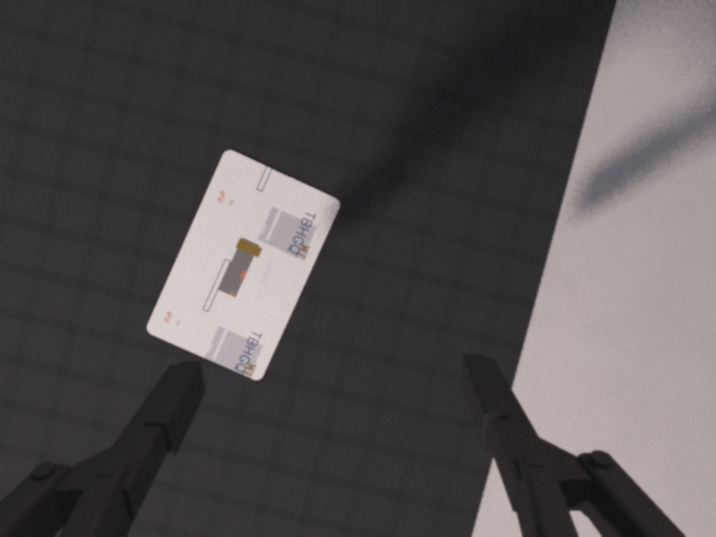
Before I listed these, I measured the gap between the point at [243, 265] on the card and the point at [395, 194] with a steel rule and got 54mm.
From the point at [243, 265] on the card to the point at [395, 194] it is 54mm.
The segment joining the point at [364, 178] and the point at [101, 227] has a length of 85mm.
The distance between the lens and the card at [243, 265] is 155mm.
